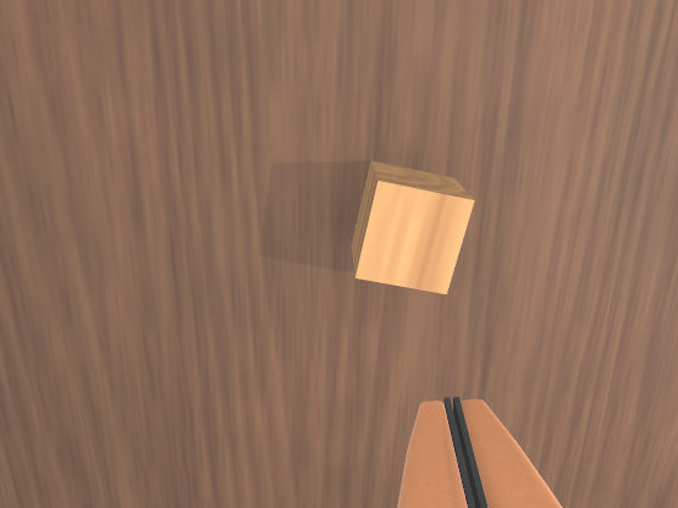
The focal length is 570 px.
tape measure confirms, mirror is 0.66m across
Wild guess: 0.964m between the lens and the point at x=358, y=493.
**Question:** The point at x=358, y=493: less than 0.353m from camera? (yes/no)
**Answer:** yes

